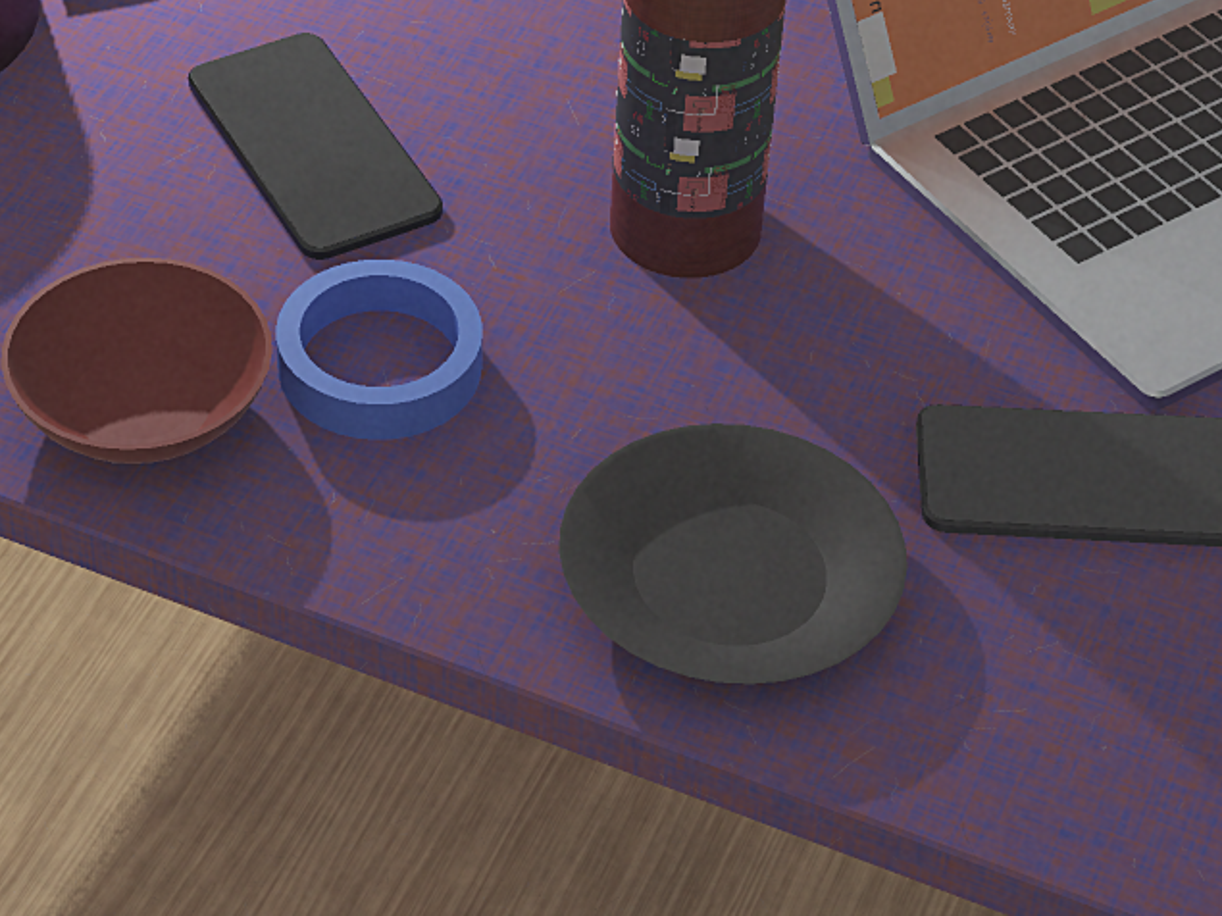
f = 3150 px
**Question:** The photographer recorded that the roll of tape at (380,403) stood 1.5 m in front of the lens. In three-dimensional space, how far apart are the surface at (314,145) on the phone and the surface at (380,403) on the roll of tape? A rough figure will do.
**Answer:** approximately 0.2 m

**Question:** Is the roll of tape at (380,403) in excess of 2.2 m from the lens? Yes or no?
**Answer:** no

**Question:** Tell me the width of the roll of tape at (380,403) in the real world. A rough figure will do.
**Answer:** approximately 0.1 m

